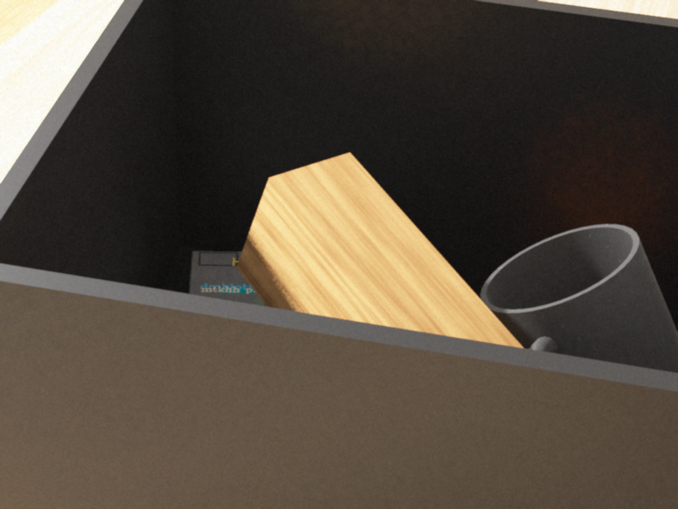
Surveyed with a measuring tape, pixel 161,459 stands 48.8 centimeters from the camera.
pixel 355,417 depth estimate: 45.2 centimeters.
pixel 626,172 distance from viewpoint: 67.2 centimeters.
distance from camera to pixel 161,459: 48.8 centimeters.
